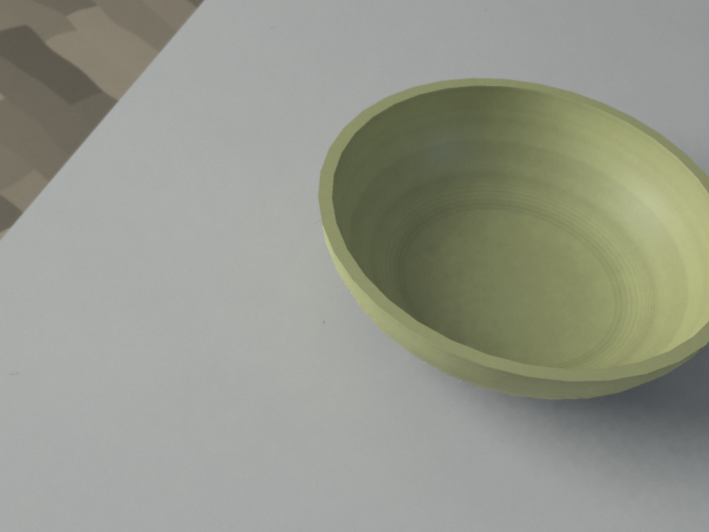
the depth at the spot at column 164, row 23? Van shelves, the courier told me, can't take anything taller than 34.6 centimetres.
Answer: 119.8 centimetres
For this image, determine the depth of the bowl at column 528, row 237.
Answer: 29.2 centimetres
